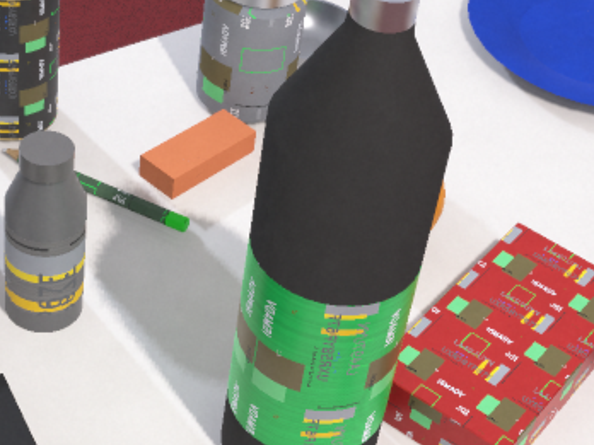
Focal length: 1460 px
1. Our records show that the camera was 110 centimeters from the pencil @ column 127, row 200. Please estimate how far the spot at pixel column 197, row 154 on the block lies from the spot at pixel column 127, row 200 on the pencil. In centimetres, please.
approx. 6.9 centimeters
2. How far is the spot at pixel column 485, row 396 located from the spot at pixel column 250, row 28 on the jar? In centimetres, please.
approx. 35.4 centimeters
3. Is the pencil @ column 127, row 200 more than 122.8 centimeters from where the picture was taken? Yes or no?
no
